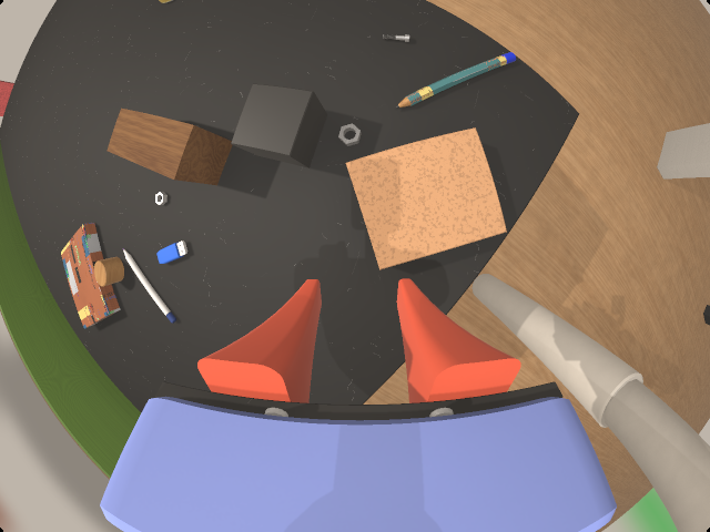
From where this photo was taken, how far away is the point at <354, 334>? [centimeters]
24.4
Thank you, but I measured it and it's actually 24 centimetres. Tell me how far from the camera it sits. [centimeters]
24
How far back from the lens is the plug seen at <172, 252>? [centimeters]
23.6
